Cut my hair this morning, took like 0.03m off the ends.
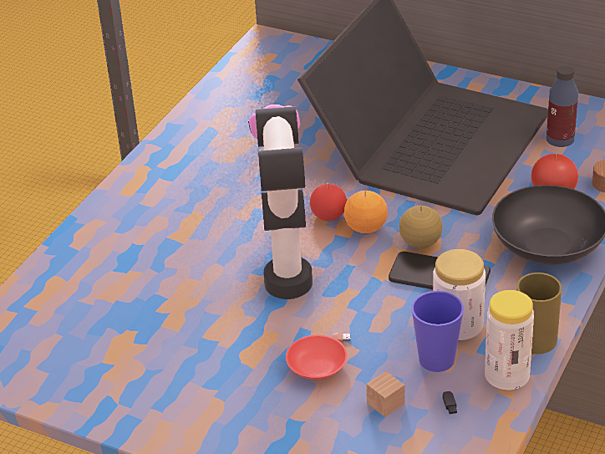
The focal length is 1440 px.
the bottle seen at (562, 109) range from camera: 2.61m
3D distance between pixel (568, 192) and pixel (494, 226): 0.17m
